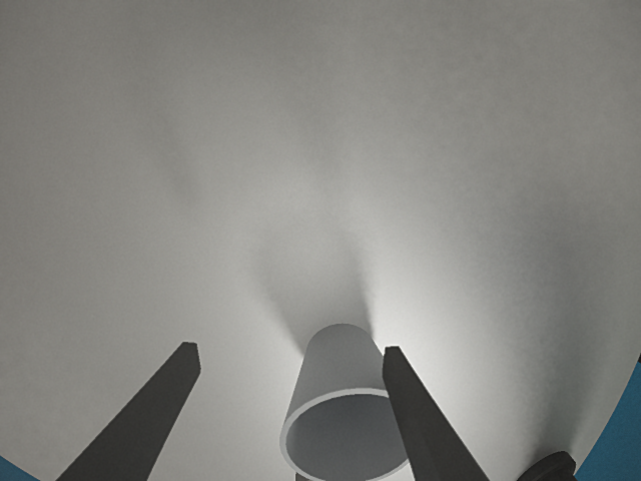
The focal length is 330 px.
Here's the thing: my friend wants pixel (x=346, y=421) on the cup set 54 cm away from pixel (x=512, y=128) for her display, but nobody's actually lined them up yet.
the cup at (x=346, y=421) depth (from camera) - 18.4 cm
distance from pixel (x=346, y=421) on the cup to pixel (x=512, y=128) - 22.5 cm
